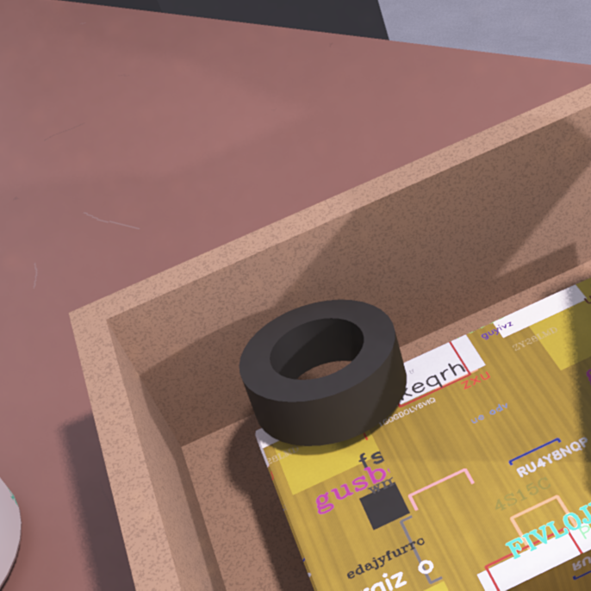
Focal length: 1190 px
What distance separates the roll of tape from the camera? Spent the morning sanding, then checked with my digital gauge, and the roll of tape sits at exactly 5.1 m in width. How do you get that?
5.1 m can't be right, so I'll go by the picture.
Real size ≈ 5.1 cm
Opposite edges: (249, 398), (399, 348)
Apparent size = sqrt((399 - 249)^2 + (398 - 348)^2) = 158 px
Distance = focal length * real size / apparent size = 1190 * 5.1 / 158 = 38.4 cm
